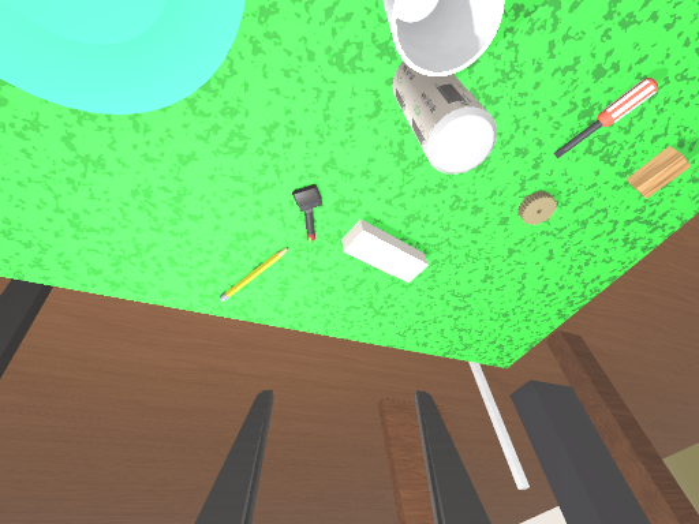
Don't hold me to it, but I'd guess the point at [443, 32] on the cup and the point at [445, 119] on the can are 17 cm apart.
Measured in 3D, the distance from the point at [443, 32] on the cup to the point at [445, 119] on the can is 9.7 cm.
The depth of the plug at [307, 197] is 45.3 cm.
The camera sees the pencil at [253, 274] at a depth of 52.7 cm.
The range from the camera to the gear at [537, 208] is 50 cm.
